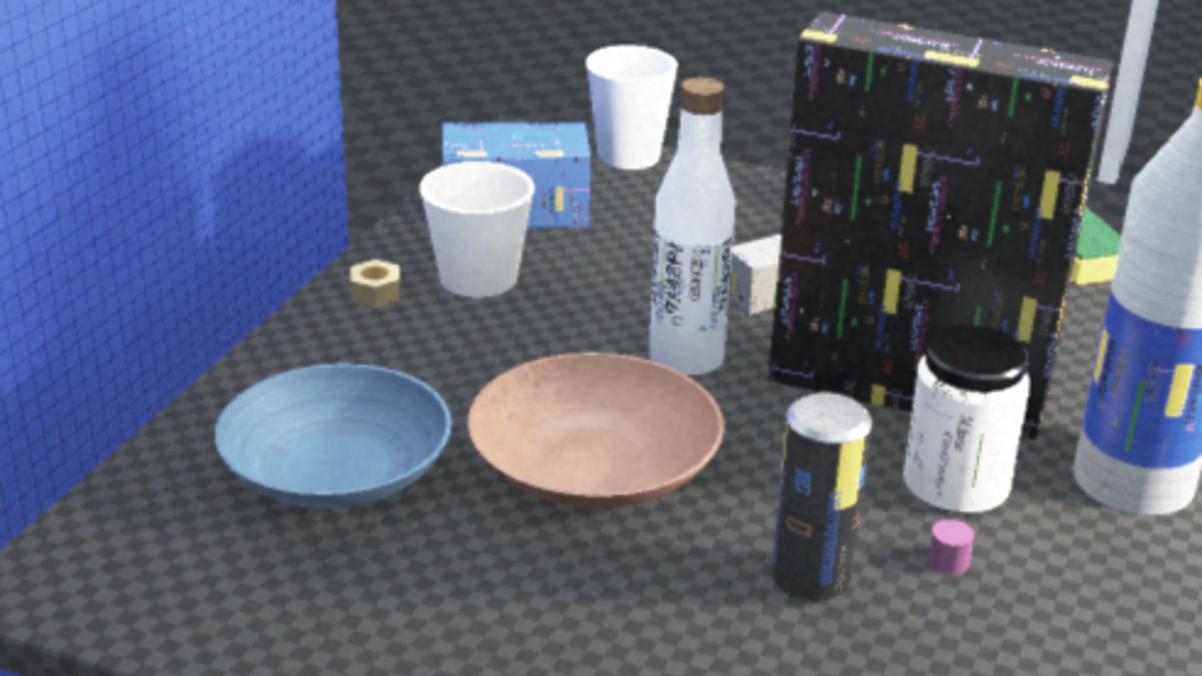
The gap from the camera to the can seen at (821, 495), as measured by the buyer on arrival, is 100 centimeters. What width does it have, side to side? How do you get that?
Depth = 100.0 cm, as given
Endpoints: (779, 493), (859, 502)
Span in pixels = √((859 - 779)² + (502 - 493)²) = 81 px
Focal length ≈ 1740 px
Actual span = depth · span in pixels / focal length = 100.0 · 81 / 1740 = 4.7 cm
